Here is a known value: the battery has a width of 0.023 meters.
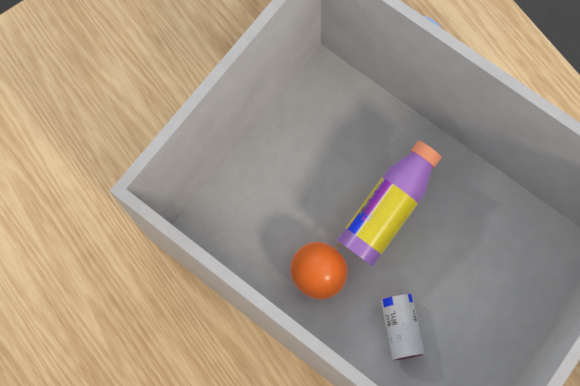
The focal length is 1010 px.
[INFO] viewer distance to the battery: 0.731 meters
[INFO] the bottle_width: 0.032 meters
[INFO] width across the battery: 0.023 meters
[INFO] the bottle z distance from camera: 0.732 meters
